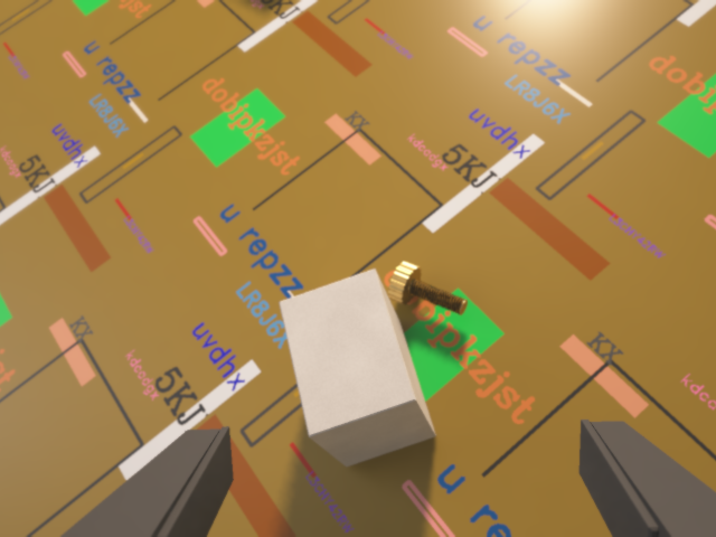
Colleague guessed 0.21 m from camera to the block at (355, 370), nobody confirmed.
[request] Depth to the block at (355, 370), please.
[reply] About 0.251 m
